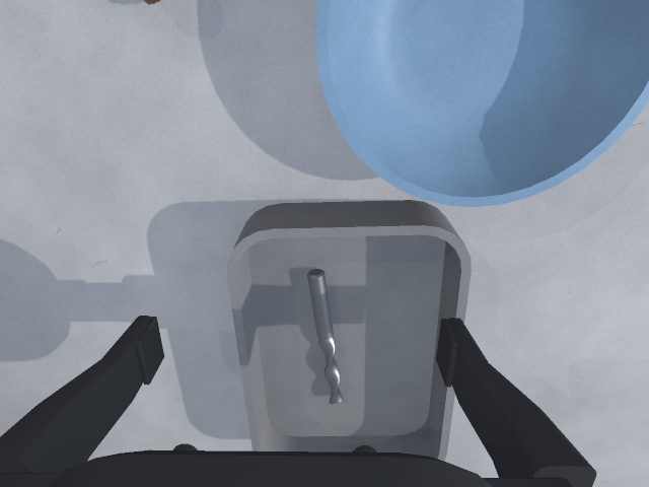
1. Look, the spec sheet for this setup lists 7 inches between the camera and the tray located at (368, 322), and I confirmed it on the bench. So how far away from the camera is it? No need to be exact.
7 inches
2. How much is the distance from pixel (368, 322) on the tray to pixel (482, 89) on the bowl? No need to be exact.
4 inches
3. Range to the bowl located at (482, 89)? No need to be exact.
5 inches
